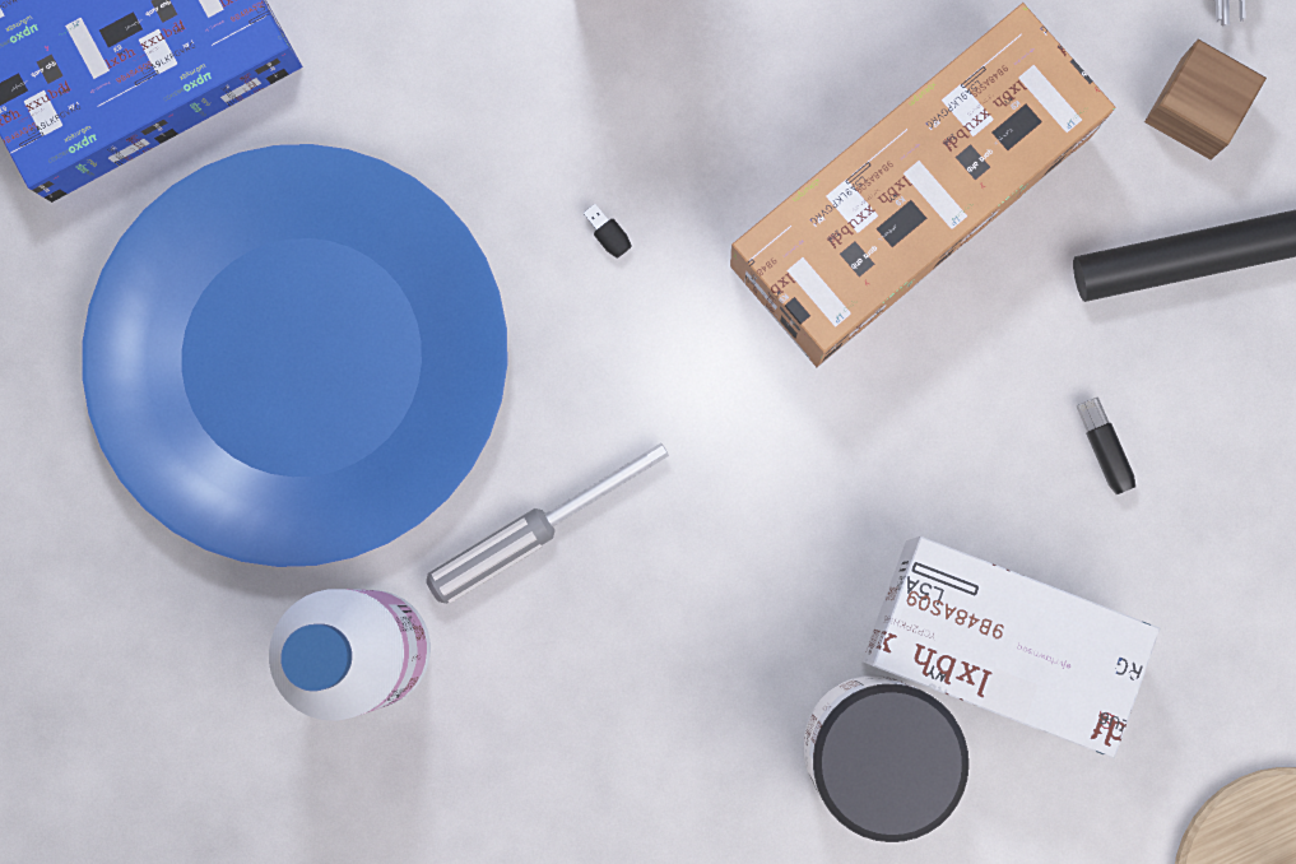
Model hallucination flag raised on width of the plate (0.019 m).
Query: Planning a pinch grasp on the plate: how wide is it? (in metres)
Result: about 0.223 m
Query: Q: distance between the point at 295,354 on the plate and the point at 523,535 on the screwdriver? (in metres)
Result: about 0.159 m
